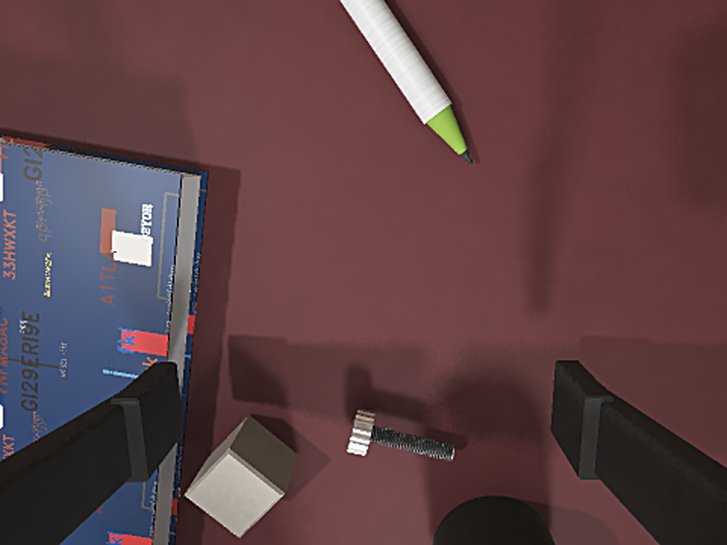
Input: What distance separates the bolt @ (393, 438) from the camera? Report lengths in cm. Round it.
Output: 17 centimeters
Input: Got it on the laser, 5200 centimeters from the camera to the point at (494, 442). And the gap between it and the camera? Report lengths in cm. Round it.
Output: It looks closer to 17 centimeters, so I'd double-check that 5200 centimeters.
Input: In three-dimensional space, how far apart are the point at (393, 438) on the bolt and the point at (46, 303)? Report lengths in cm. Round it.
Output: 11 centimeters
